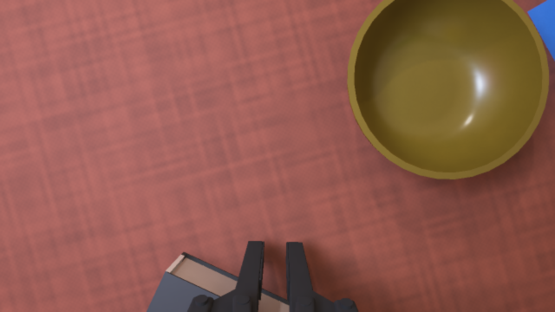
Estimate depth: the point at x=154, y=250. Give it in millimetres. 187
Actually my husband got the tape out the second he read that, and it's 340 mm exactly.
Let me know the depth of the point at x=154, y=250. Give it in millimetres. 340
